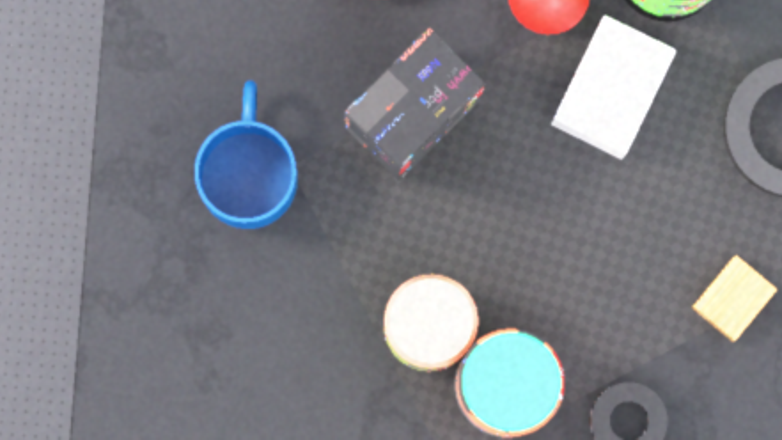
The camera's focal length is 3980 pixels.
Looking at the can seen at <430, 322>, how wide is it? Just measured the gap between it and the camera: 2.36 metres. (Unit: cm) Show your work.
Distance from the camera = 236.0 cm (from the question)
Edge pixels: (385, 322), (476, 322)
Apparent size = 476 - 385 = 91 px
Actual size = distance from the camera * apparent size / focal length = 236.0 * 91 / 3980 = 5.4 cm
